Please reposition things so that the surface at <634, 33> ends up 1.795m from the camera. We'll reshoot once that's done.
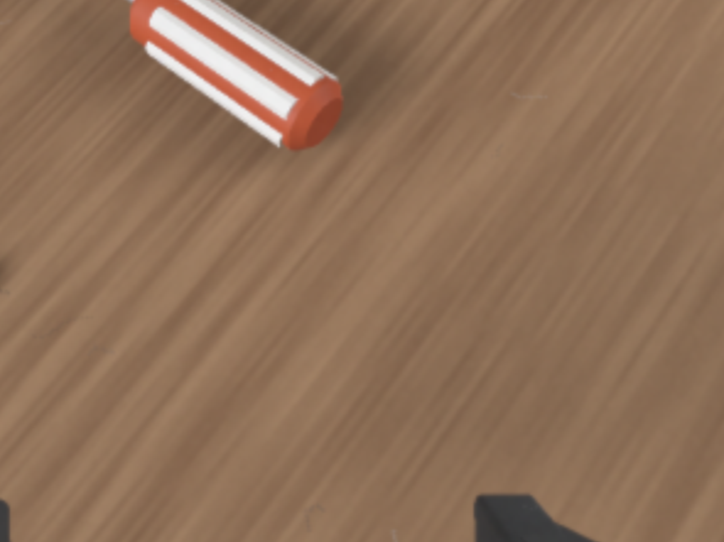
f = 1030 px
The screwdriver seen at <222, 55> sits 0.248m from the camera.
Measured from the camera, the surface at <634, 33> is 0.279m away.
